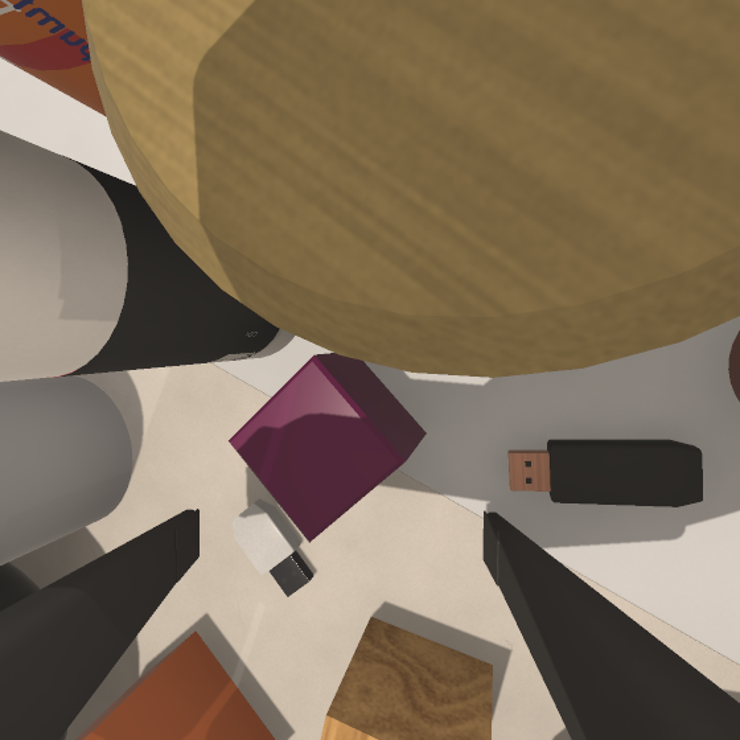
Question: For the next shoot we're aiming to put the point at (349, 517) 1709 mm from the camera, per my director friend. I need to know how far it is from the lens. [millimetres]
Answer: 162

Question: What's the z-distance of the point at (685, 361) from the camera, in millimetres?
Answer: 130

